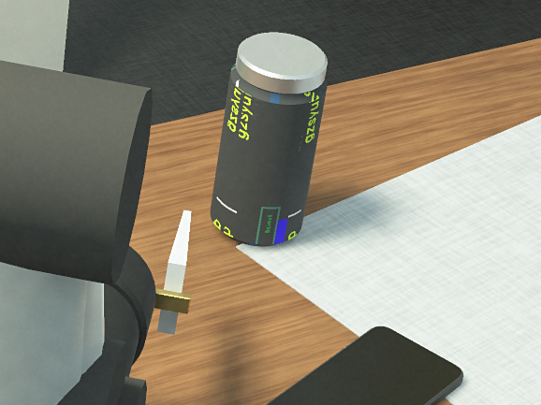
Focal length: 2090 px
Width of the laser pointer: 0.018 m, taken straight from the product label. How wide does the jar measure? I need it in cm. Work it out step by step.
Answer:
Depth: about 144.7 cm
Endpoints: (222, 131), (315, 147)
Apparent size = sqrt((315 - 222)^2 + (147 - 131)^2) = 94 px
Real size = depth * apparent size / focal length = 144.7 * 94 / 2090 = 6.5 cm
